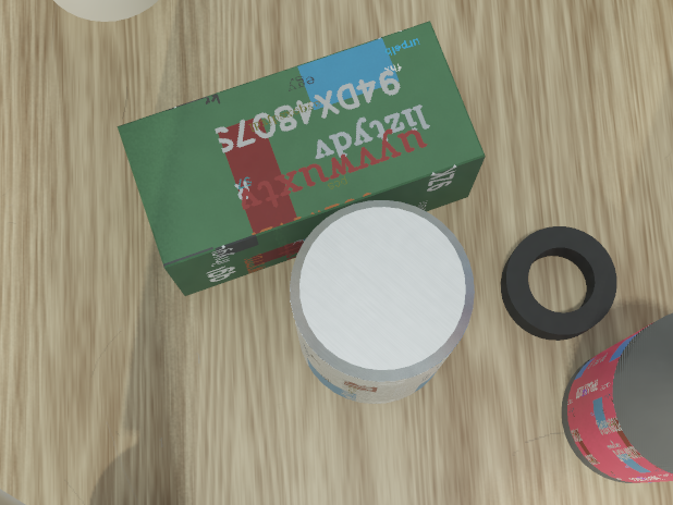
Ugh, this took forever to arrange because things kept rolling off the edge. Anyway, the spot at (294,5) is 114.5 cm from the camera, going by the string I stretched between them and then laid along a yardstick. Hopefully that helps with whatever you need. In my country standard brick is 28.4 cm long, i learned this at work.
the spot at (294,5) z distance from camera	114.5 cm
